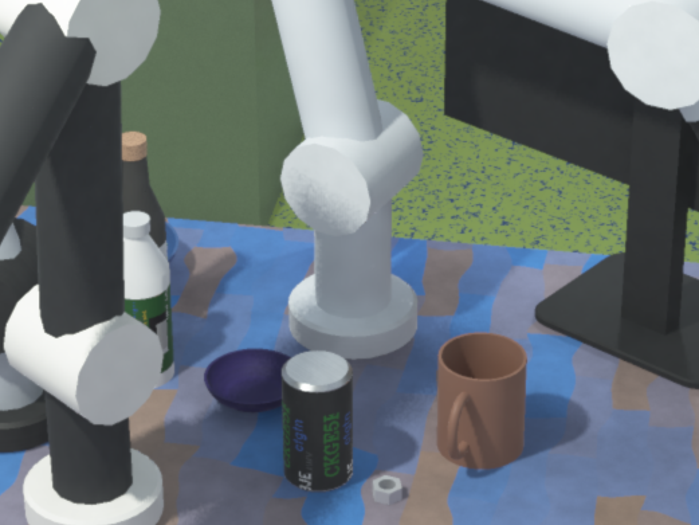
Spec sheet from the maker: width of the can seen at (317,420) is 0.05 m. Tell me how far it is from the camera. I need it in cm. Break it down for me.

Actual size = 5.0 cm, as given
Opposite edges: (283, 421), (352, 421)
Apparent size = 352 − 283 = 69 px
Focal length ≈ 2460 px
Depth = focal length × actual size ÷ apparent size = 2460 × 5.0 ÷ 69 = 178.3 cm
